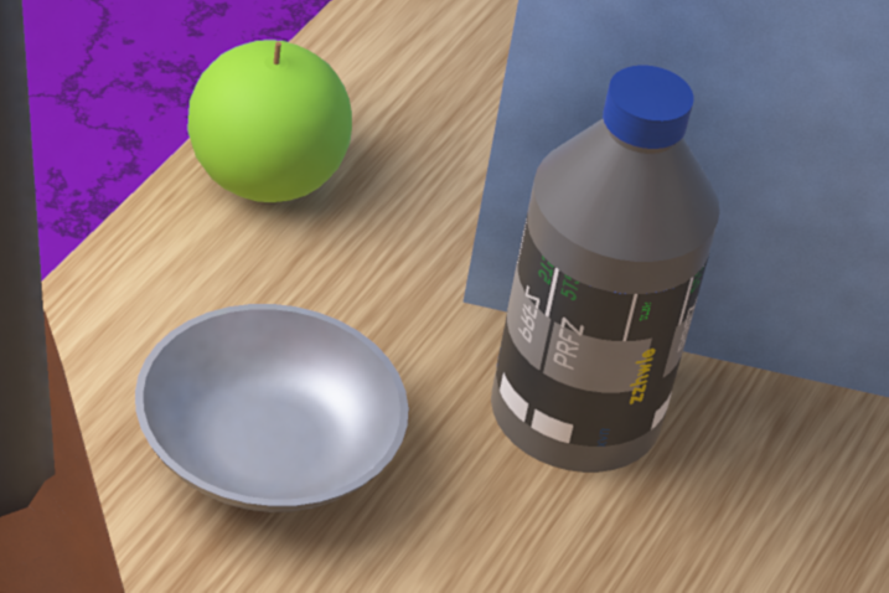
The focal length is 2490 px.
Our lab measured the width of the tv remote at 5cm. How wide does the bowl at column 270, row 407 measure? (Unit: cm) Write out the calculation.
Depth ≈ 92.6 cm
Edges: (135, 408), (407, 408)
Size in pixels = 407 − 135 = 272 px
Real size = depth × size in pixels ÷ focal length = 92.6 × 272 ÷ 2490 = 10.1 cm
